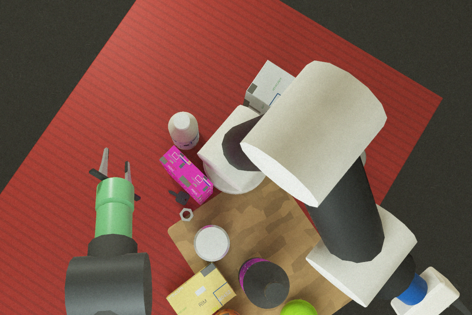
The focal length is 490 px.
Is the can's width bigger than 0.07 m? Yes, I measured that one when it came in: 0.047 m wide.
no
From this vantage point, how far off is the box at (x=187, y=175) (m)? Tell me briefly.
It's 0.609 m away.
